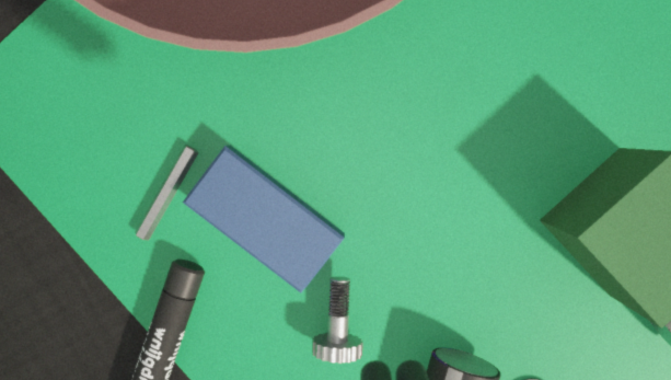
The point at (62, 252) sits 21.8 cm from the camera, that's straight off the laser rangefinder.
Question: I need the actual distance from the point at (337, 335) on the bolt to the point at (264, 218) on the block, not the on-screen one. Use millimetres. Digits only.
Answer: 45

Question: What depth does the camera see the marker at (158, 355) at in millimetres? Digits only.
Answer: 208

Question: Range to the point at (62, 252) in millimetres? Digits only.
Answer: 218

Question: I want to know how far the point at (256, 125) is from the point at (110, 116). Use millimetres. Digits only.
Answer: 50

